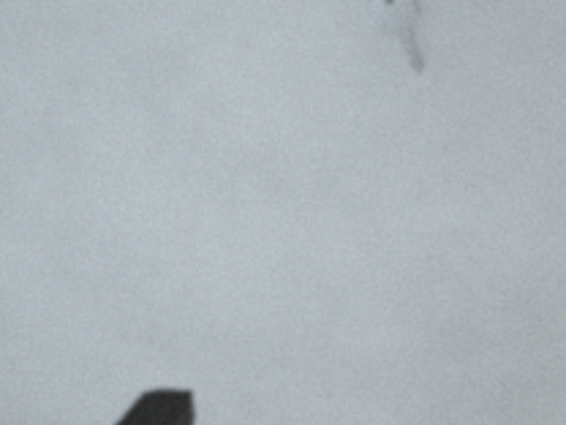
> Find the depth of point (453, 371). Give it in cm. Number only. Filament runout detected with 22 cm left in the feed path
44.5
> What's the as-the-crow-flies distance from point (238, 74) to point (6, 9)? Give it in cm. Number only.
11.7
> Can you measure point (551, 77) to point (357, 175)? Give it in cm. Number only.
11.2
